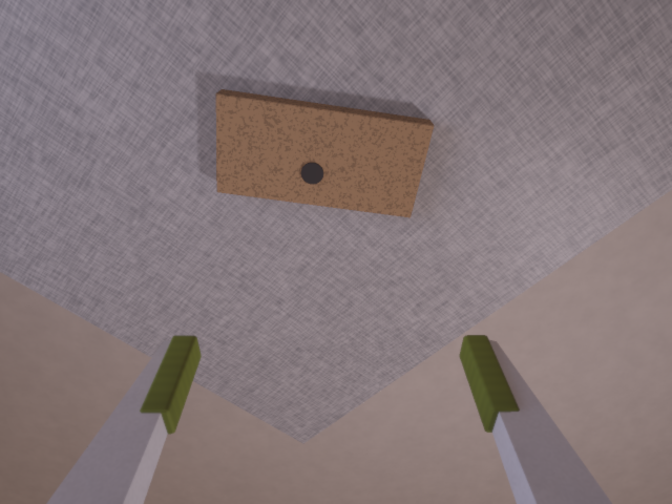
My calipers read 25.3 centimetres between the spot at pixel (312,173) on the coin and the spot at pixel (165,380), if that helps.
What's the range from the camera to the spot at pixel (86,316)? approximately 42.4 centimetres
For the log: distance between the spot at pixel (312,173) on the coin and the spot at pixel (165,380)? 25.3 centimetres
